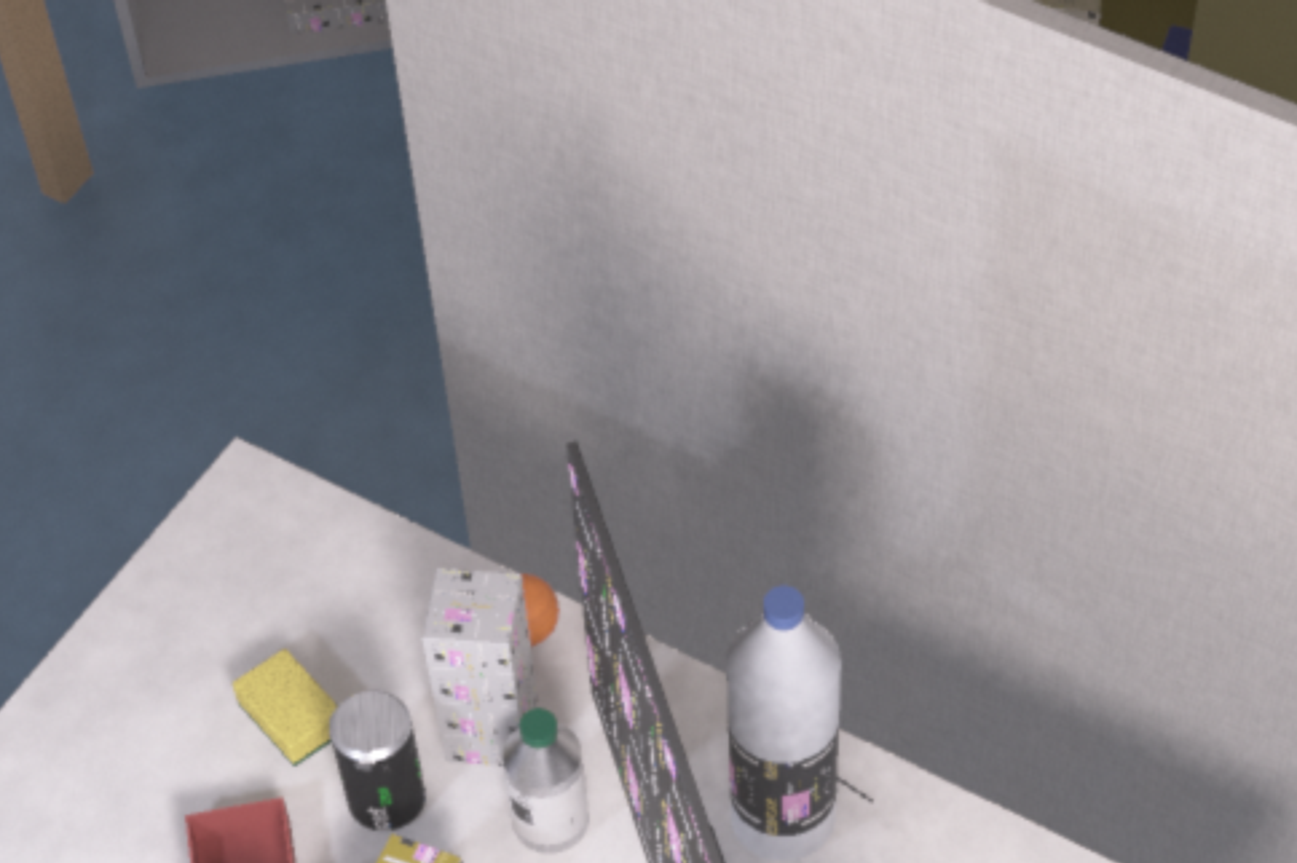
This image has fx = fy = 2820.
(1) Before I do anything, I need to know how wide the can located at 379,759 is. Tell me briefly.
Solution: Around 0.06 m, I'd say.
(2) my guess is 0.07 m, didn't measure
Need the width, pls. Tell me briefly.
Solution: About 0.06 m.
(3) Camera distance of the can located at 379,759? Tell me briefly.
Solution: Approximately 2.25 m.
